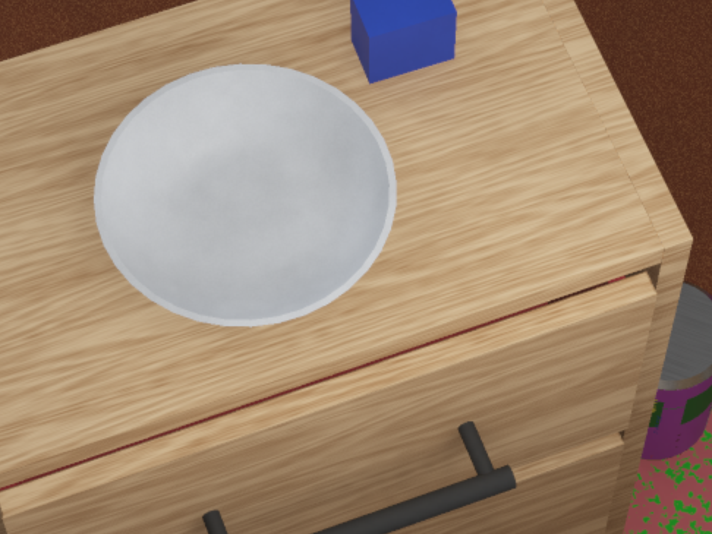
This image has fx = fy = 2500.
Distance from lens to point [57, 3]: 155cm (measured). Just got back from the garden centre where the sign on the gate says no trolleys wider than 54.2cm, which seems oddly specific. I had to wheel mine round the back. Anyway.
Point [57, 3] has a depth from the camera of 155cm.
